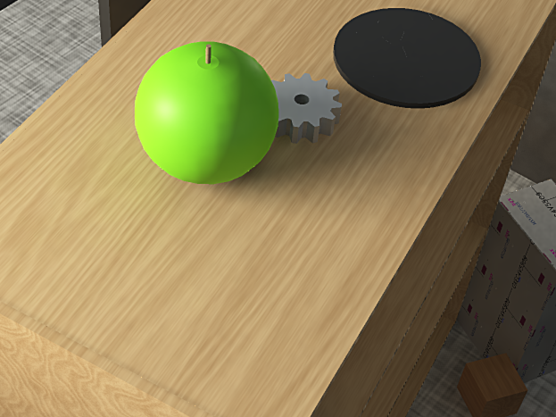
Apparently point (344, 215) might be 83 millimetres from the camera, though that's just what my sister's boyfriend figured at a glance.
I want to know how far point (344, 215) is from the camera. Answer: About 520 millimetres.
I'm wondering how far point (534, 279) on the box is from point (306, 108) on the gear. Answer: About 396 millimetres.
